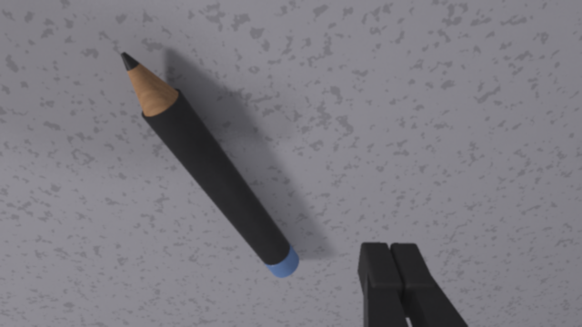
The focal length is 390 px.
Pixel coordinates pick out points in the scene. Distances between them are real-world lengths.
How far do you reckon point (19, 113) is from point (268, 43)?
107 mm
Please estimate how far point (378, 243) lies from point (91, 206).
154 mm
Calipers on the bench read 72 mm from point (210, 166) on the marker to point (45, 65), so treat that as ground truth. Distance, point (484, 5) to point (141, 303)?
253 mm
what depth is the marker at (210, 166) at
165 mm
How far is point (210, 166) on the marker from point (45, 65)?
72 mm
